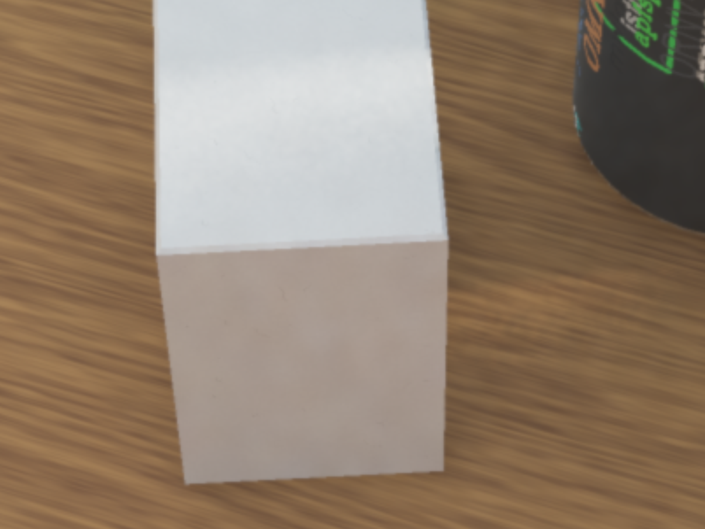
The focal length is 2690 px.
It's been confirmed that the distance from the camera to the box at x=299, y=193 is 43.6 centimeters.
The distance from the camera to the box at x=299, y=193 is 43.6 centimeters.
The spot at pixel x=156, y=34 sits 45.7 centimeters from the camera.
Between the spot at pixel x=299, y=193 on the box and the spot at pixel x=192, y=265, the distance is 2.1 centimeters.
